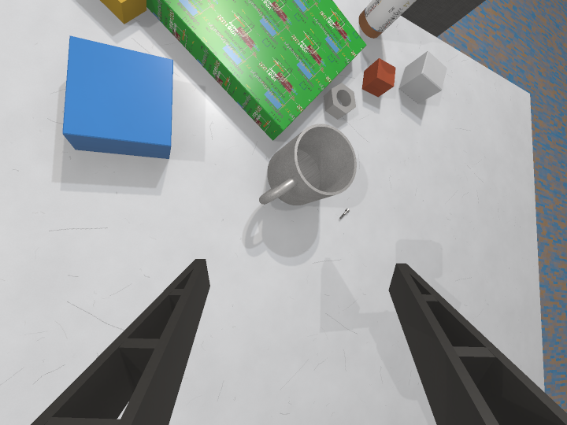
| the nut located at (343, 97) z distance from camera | 403mm |
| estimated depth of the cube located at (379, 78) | 403mm |
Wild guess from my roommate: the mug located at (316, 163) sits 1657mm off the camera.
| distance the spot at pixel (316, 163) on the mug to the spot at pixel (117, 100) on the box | 231mm |
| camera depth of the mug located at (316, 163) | 375mm |
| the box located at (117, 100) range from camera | 250mm |
